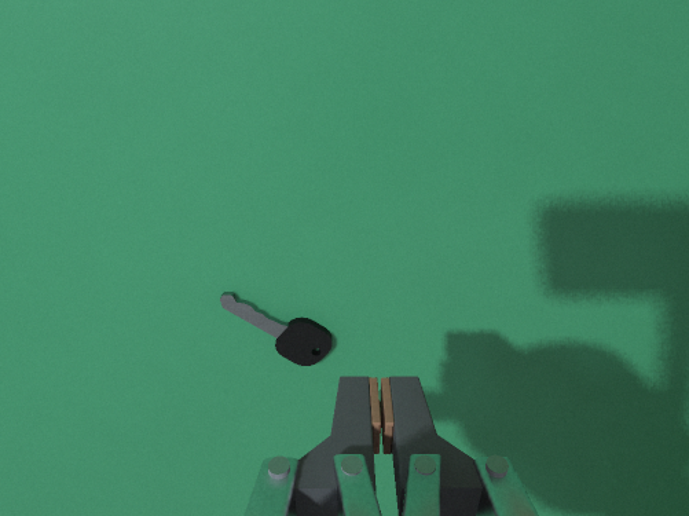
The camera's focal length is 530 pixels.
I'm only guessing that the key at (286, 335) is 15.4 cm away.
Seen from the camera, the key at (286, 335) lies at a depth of 21.9 cm.
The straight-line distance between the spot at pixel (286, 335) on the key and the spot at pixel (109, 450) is 11.9 cm.
